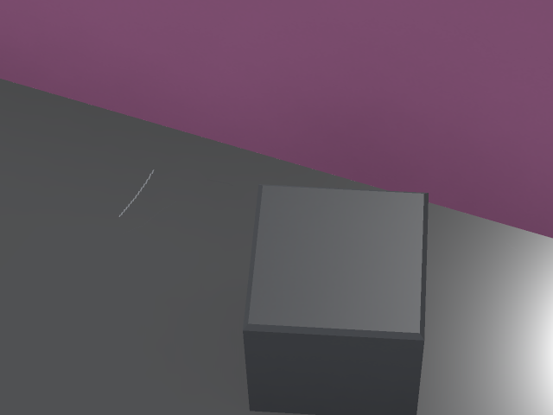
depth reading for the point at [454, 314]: 36 cm
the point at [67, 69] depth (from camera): 39 cm
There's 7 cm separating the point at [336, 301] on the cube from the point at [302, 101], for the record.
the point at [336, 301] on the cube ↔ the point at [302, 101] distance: 7 cm
